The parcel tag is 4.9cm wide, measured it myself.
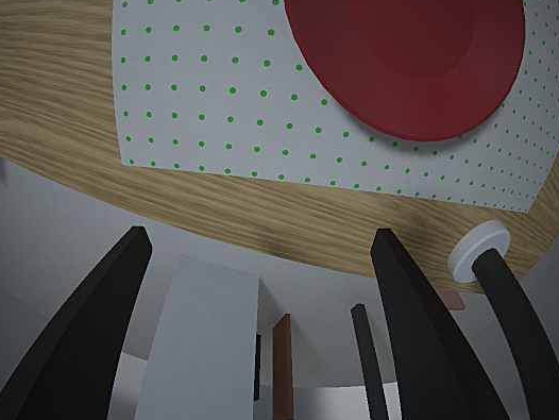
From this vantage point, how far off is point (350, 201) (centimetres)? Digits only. 19.9
